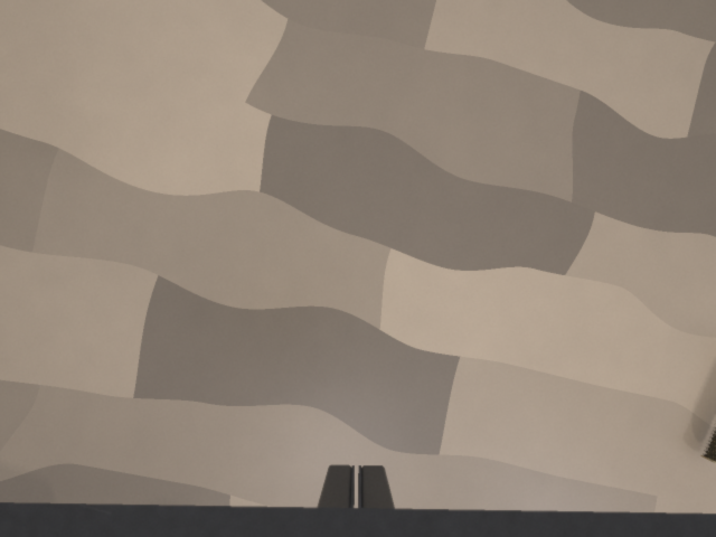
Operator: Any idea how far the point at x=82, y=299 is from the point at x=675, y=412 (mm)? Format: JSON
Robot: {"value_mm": 331}
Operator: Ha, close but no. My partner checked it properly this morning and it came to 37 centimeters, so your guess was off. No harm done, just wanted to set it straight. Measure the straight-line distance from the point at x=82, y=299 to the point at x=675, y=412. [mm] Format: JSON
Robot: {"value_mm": 370}
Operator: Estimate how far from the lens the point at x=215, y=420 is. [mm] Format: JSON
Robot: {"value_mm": 276}
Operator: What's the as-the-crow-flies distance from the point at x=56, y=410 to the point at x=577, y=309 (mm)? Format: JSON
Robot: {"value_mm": 308}
